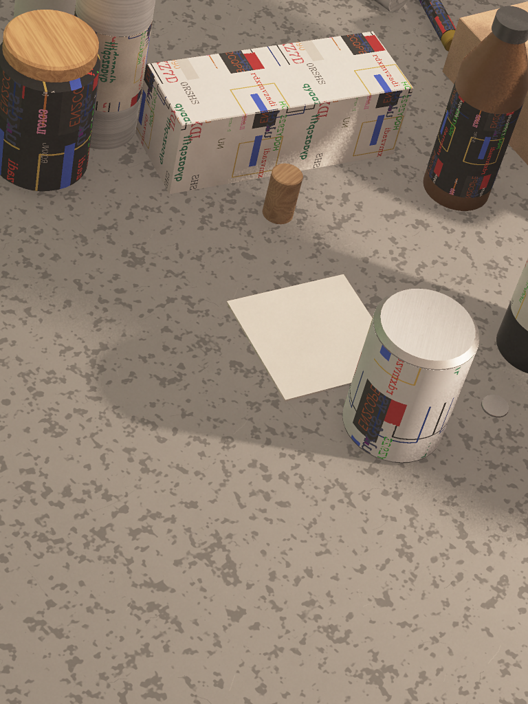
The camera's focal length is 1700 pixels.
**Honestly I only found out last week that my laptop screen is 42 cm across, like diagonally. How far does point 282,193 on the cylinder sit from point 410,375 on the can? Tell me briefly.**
Looks like 25 cm.

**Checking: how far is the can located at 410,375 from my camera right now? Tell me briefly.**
About 113.5 cm from the camera.

